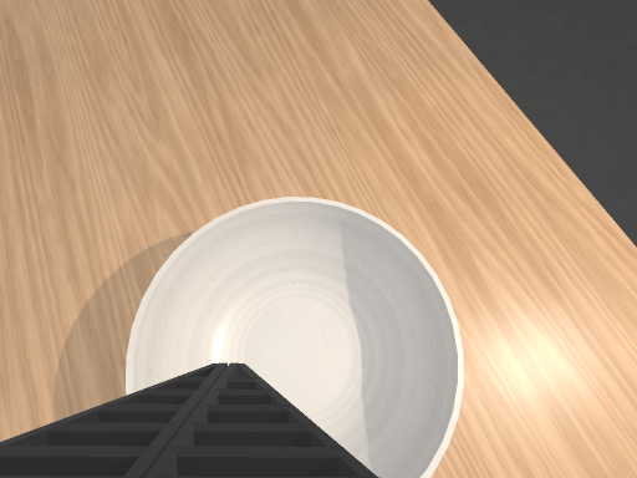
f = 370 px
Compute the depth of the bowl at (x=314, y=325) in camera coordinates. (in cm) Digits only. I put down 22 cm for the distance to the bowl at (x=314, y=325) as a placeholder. 23
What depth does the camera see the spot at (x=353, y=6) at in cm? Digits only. 36
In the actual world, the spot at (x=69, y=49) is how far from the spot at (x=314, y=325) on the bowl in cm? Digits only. 31
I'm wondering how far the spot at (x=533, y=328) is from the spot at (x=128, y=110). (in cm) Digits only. 34
